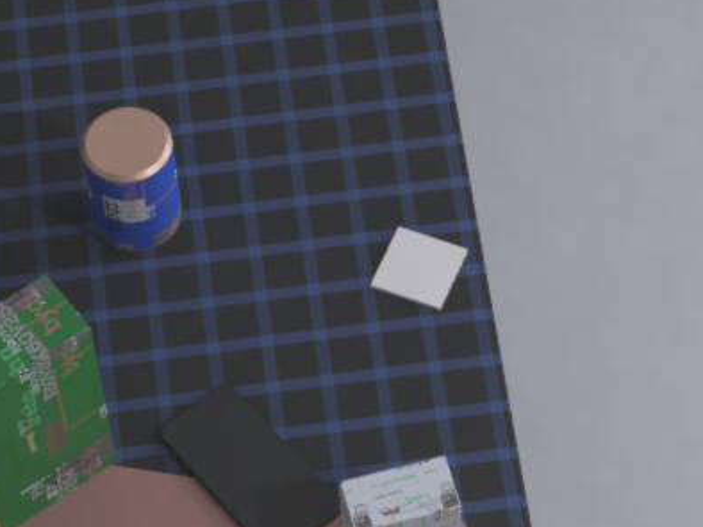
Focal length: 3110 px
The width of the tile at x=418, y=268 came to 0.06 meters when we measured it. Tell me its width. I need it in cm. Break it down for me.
Physical size ~ 6.0 cm (your figure)
So the width is 6.0 cm.
